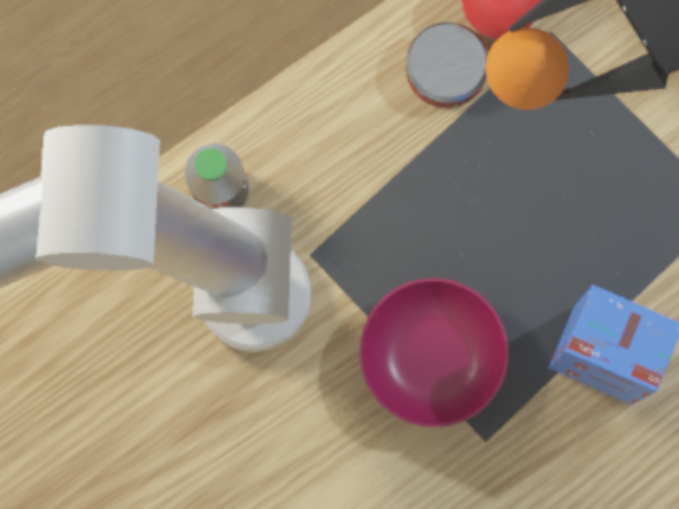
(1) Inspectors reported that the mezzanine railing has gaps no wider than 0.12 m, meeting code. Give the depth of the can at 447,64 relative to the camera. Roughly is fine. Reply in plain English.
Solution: The camera depth at the can at 447,64 is 1.8 m.
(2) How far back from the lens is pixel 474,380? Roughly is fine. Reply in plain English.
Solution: Relative to the camera, pixel 474,380 sits at a depth of 1.8 m.
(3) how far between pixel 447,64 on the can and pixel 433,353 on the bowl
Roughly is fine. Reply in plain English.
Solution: Pixel 447,64 on the can and pixel 433,353 on the bowl are 0.3 m apart.
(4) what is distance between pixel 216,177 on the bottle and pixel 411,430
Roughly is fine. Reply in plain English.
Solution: The direct distance between pixel 216,177 on the bottle and pixel 411,430 works out to 0.3 m.
